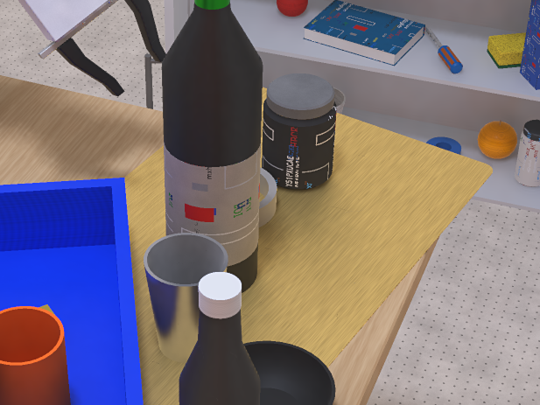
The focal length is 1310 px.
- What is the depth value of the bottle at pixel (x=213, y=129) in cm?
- 112.8 centimetres from the camera.
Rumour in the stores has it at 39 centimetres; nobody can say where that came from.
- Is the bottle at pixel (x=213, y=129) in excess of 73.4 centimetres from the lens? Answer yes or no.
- yes
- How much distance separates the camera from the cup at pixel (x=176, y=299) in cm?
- I'd estimate 112 centimetres.
